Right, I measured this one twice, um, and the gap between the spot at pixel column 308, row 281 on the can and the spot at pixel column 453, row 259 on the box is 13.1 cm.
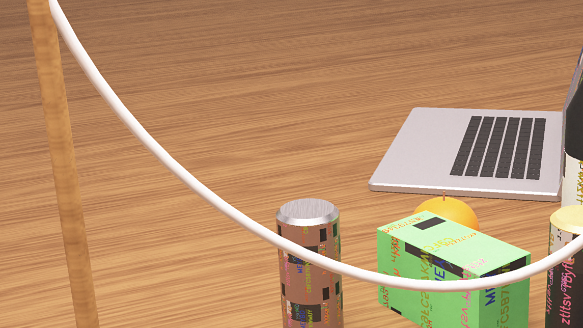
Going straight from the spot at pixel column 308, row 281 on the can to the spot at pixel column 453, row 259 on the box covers 13.1 cm.
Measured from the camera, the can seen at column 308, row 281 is 73.3 cm away.
